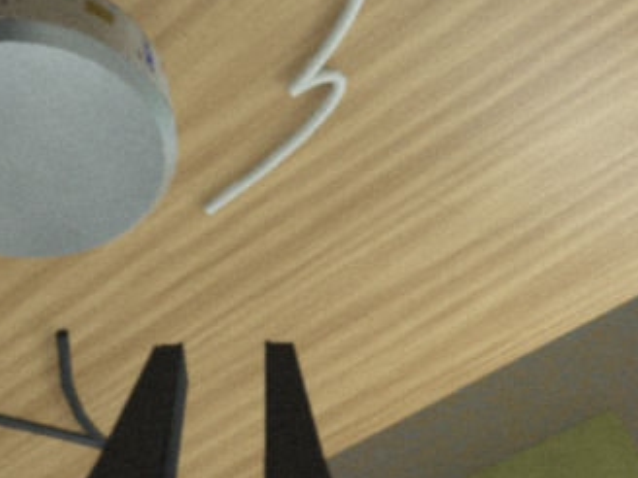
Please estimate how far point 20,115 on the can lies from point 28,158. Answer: Point 20,115 on the can and point 28,158 are 1.5 cm apart.
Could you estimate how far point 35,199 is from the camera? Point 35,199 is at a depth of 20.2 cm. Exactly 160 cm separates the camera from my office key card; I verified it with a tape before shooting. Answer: Point 35,199 is at a depth of 20.2 cm.
